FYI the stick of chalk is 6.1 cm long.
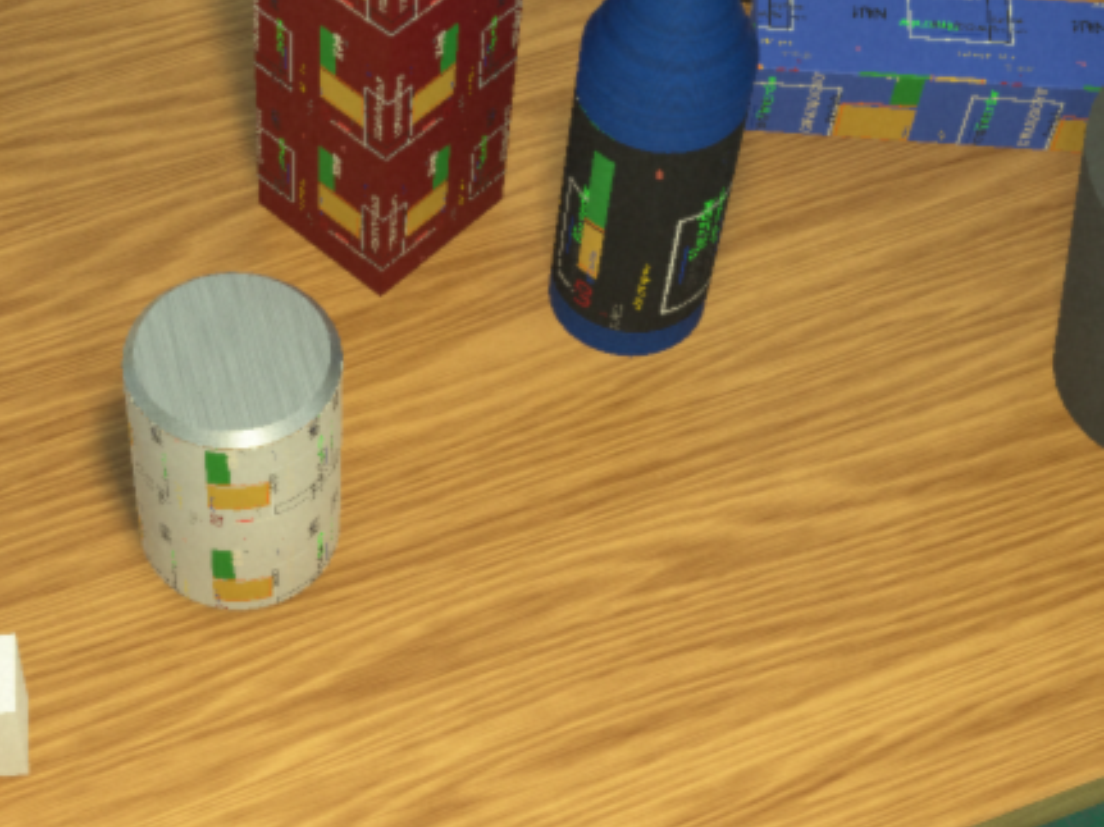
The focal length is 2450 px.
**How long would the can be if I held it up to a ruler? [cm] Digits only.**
12.4

